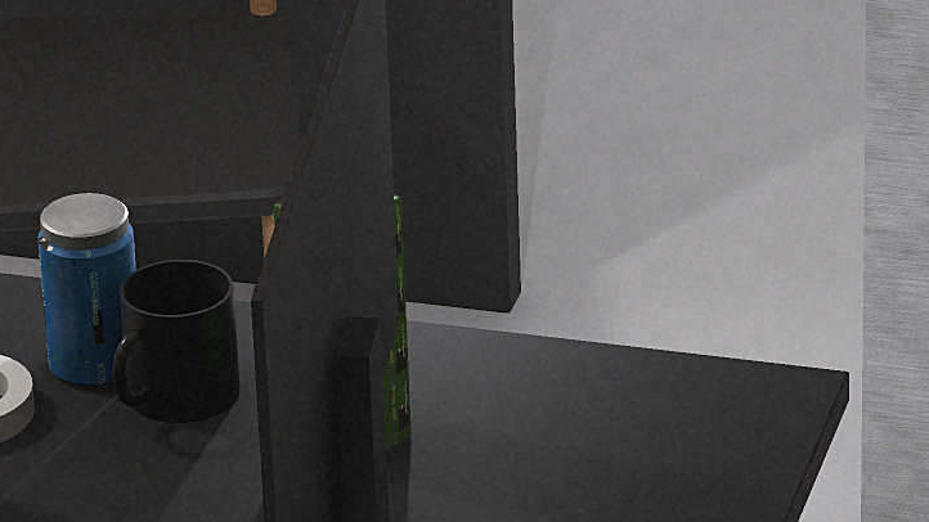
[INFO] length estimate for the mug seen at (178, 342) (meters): 0.14
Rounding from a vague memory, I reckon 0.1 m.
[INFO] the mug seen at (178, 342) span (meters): 0.14
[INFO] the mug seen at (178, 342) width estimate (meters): 0.1
